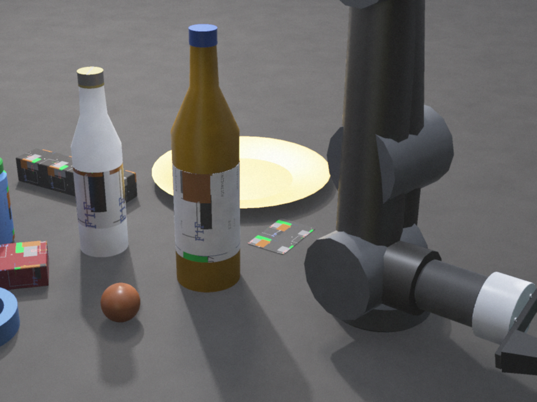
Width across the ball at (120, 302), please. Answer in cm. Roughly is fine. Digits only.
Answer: 4
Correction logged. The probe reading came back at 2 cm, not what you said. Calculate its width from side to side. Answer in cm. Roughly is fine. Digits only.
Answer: 2
